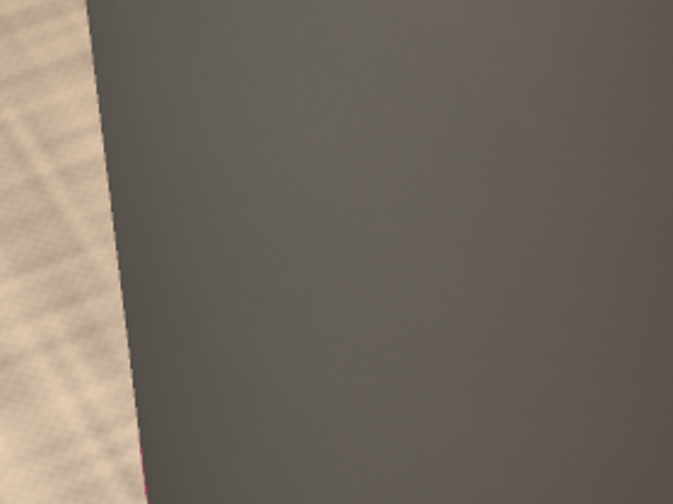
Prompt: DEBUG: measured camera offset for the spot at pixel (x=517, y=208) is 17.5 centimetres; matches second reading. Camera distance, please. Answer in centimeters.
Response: The spot at pixel (x=517, y=208) is at a depth of 17.5 cm.

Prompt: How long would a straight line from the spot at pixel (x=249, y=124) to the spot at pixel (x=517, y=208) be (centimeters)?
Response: The segment joining the spot at pixel (x=249, y=124) and the spot at pixel (x=517, y=208) has a length of 1.7 cm.

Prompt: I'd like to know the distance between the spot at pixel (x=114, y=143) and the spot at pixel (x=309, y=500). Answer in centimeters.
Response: Taking depth into account, the spot at pixel (x=114, y=143) and the spot at pixel (x=309, y=500) are 2.7 cm apart.

